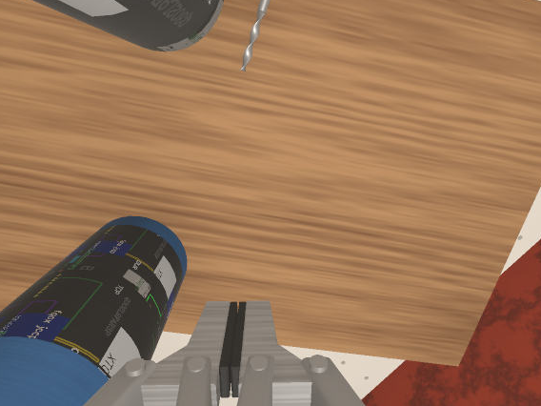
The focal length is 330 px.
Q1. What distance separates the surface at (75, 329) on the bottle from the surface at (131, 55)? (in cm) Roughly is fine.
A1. 14

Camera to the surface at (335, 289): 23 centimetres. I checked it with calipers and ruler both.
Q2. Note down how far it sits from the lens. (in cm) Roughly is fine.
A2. 23

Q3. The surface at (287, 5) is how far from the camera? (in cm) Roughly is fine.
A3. 18

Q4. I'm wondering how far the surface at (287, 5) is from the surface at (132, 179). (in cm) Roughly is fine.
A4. 13

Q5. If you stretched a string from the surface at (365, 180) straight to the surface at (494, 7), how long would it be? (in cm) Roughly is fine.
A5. 12

